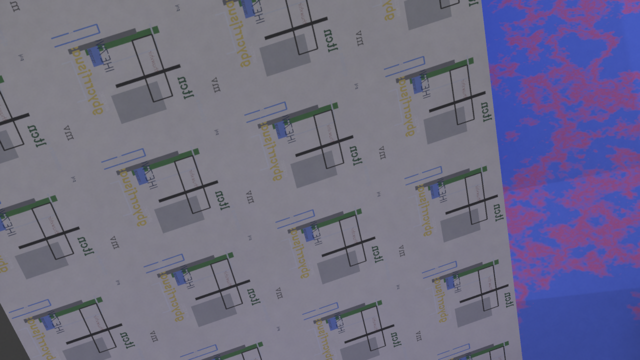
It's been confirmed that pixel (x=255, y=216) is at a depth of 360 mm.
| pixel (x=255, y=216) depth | 360 mm. |
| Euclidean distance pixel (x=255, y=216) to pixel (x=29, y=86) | 83 mm. |
